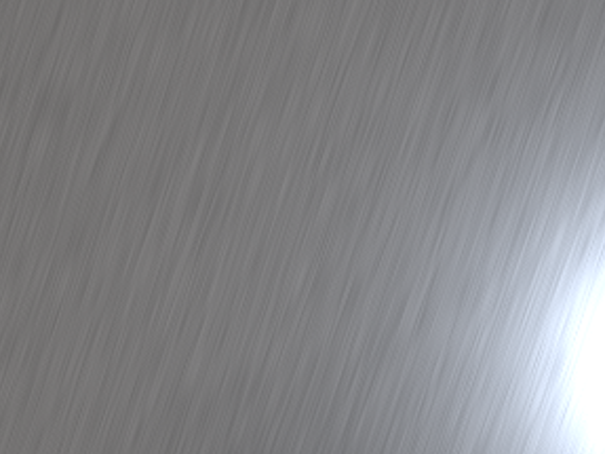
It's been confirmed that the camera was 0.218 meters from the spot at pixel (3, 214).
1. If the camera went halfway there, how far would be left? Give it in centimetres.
10.9 centimeters
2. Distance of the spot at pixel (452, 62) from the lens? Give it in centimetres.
Approx. 21.5 centimeters
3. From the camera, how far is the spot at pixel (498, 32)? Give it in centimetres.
Approx. 21.5 centimeters
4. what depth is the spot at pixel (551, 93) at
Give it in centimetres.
Approx. 21.5 centimeters
